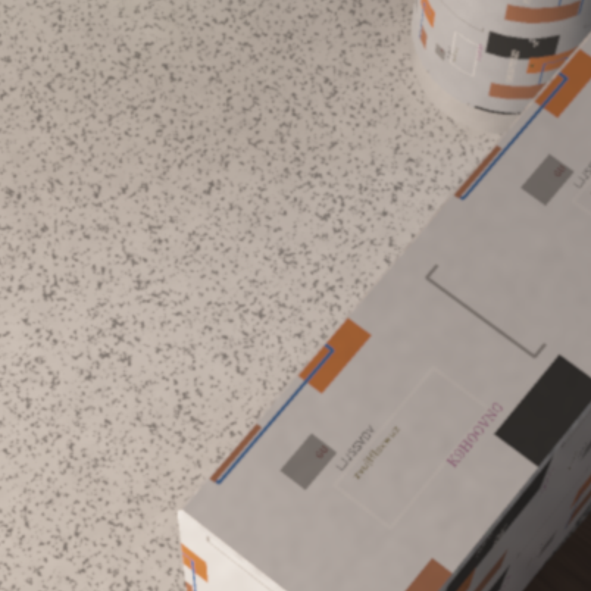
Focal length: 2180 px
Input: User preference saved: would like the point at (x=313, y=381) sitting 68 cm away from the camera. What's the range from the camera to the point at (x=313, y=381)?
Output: about 52.2 cm
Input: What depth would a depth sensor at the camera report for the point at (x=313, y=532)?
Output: about 50.7 cm
